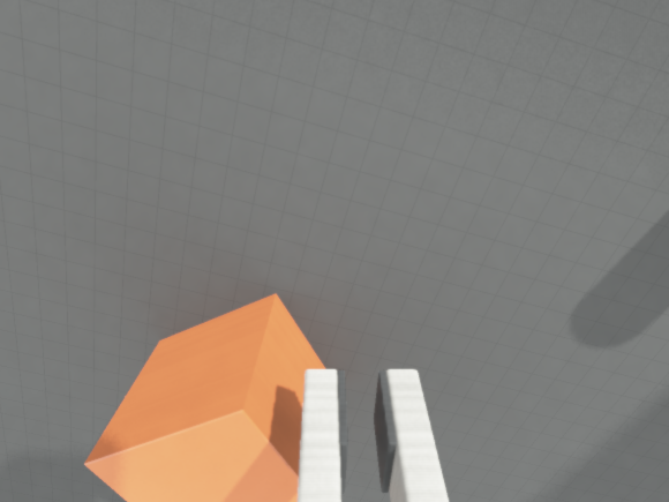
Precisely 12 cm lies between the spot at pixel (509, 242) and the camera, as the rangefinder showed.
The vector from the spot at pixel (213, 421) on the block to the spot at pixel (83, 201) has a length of 7 cm.
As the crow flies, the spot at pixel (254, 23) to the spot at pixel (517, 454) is 17 cm.
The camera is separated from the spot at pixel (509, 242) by 12 cm.
